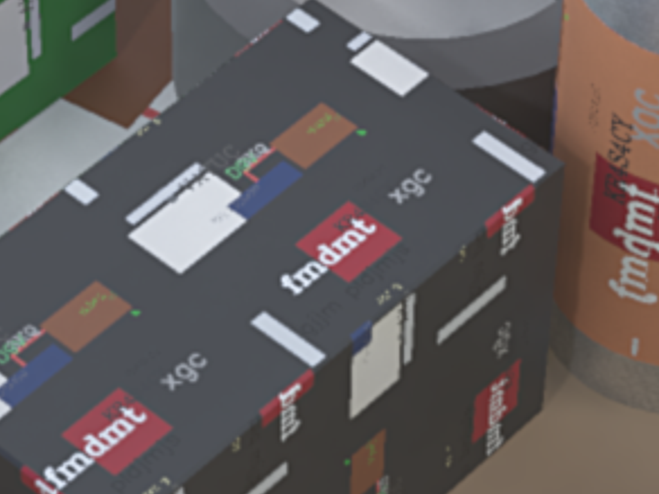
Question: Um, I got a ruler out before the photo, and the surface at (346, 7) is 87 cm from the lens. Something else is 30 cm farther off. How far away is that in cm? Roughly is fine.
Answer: 117 cm

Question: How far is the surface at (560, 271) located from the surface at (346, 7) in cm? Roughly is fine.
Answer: Approx. 11 cm

